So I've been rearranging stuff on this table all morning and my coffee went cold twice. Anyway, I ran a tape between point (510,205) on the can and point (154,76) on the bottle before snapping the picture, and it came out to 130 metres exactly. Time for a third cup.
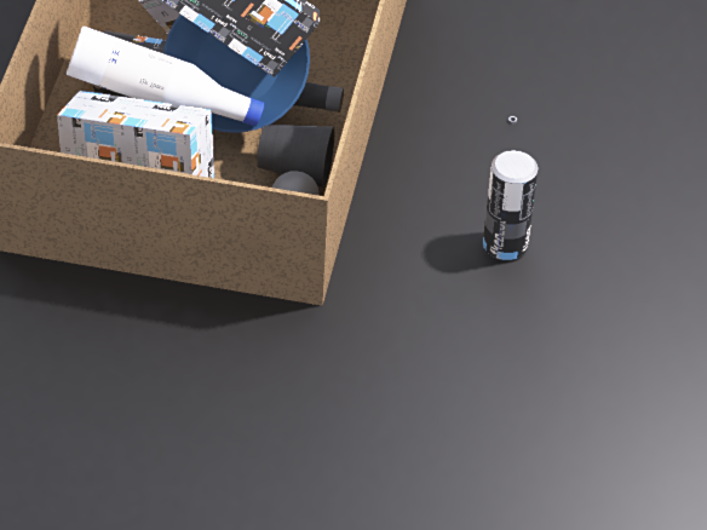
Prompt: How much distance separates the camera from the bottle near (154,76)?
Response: 3.09 metres

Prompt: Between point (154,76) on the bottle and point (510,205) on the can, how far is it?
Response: Roughly 0.44 metres. The 130 metres figure must have the wrong number or unit.

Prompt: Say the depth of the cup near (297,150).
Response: 3.12 metres

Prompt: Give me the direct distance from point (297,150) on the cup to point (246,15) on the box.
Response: 0.17 metres

